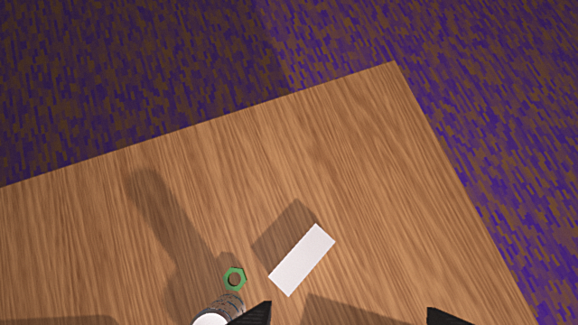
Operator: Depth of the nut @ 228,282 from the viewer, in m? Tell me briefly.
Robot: 0.456 meters or so.
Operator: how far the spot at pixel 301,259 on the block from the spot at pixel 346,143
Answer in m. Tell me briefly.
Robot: Looks like 0.219 meters.
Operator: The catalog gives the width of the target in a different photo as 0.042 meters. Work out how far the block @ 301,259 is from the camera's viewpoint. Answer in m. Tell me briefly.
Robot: It's 0.453 meters away.
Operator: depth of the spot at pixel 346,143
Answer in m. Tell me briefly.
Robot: Approximately 0.542 meters.
